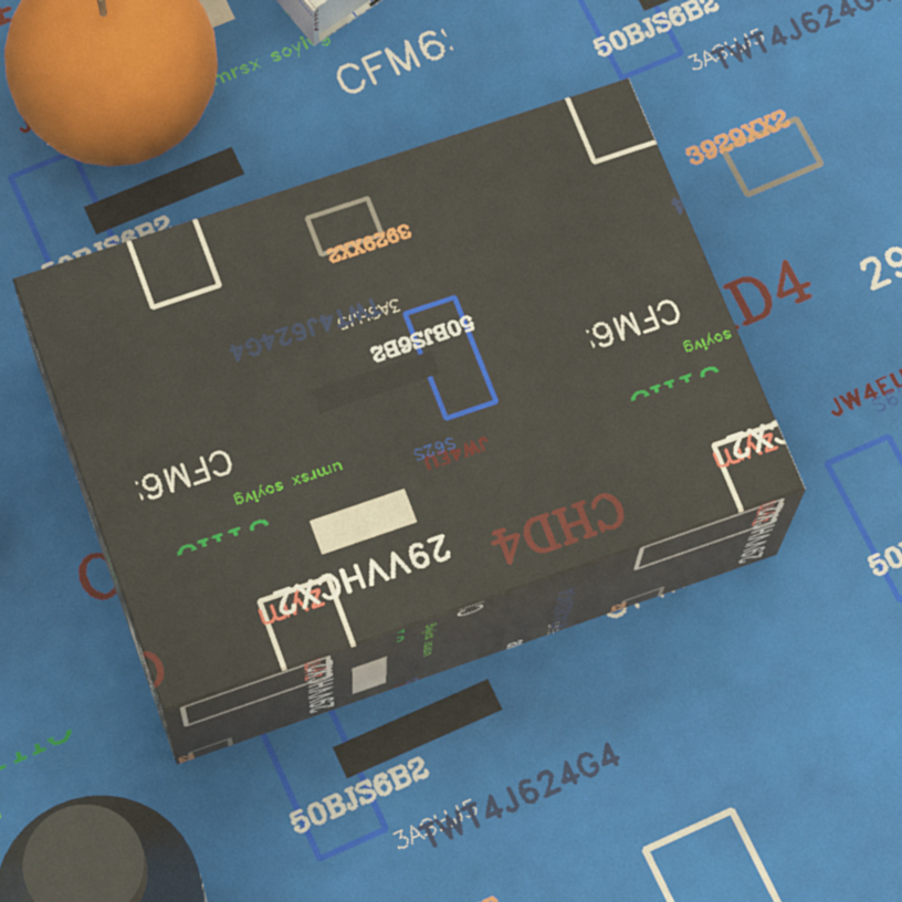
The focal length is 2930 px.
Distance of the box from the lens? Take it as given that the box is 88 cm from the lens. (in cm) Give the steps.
Depth: about 88.0 cm (from the question)
Answer: 88.0 cm
